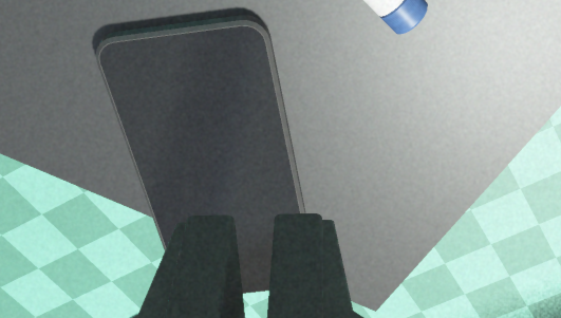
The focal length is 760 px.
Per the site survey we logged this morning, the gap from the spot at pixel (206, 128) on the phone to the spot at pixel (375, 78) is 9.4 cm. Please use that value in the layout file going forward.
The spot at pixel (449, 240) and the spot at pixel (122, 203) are 20.1 cm apart.
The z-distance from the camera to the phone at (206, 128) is 41.3 cm.
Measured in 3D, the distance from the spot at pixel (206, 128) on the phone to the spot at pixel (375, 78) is 9.4 cm.
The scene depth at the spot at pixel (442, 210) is 45.1 cm.
